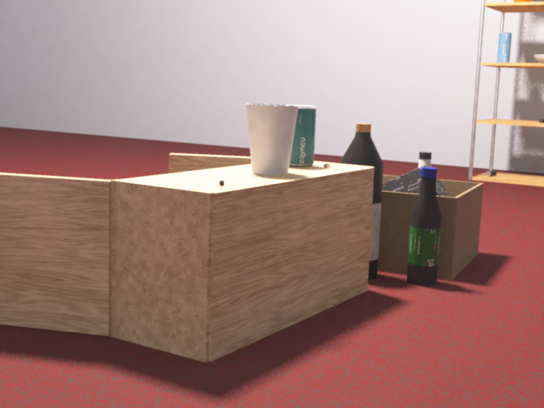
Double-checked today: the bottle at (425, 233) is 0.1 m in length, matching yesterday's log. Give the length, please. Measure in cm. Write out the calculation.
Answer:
Real span = 10.0 cm (as stated)
No estimate is needed, so the answer is 10.0 cm.
